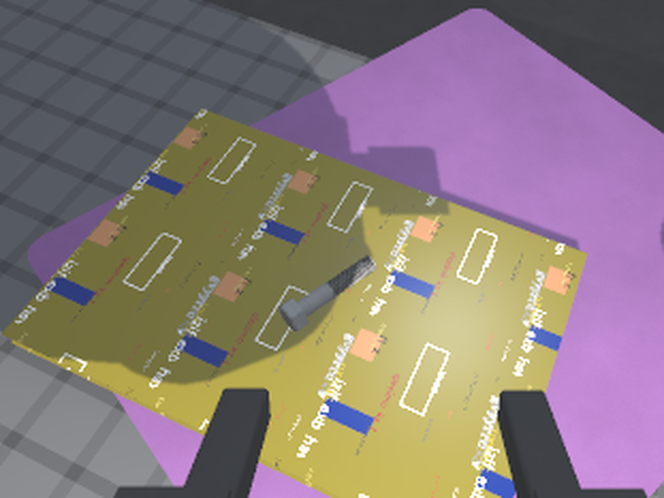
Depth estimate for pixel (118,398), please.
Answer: Its depth is about 25.6 centimetres.
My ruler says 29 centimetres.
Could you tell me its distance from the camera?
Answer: 29 centimetres from the camera.
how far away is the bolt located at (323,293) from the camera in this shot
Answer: 29 centimetres.
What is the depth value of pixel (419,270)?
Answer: That's 30.9 centimetres.
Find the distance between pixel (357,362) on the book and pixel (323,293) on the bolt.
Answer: I get 3.7 centimetres.
